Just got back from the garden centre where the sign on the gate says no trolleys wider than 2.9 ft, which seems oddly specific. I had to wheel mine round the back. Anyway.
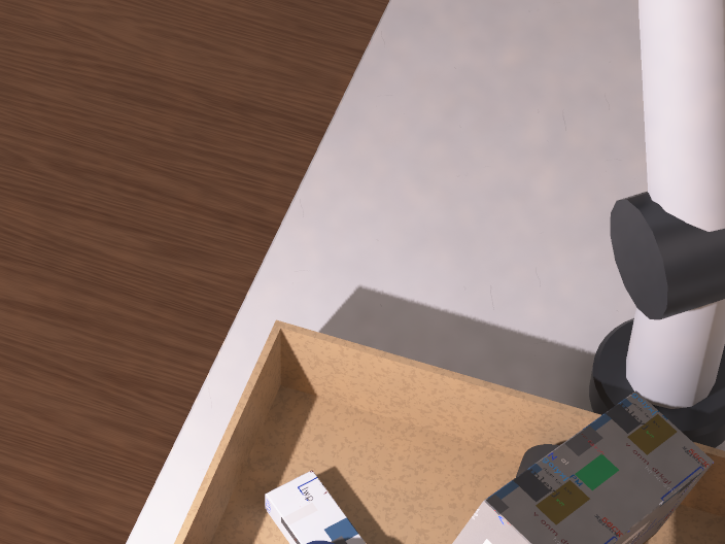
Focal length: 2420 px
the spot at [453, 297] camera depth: 6.1 ft
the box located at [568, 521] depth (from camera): 5 ft
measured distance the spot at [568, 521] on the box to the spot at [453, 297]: 1.2 ft
